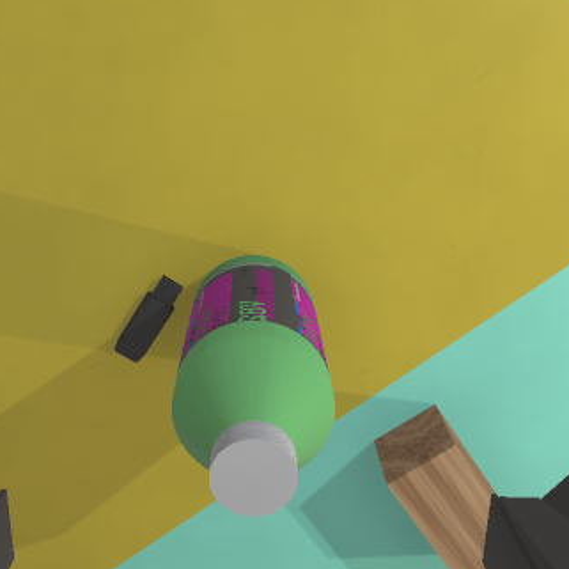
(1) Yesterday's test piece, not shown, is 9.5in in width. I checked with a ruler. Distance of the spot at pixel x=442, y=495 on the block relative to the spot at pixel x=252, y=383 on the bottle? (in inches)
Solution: About 6.5in.
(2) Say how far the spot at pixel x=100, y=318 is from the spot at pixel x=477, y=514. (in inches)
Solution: About 8.8in.
